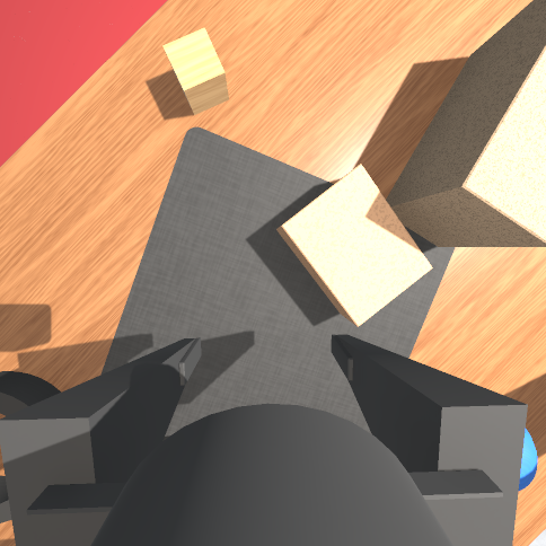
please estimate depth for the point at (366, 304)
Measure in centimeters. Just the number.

17.6

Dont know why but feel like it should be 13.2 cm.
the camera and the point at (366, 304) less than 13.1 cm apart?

no

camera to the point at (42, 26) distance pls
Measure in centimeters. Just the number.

80.7

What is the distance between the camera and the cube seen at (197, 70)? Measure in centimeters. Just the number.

15.5

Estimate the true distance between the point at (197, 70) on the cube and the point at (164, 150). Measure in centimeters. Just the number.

6

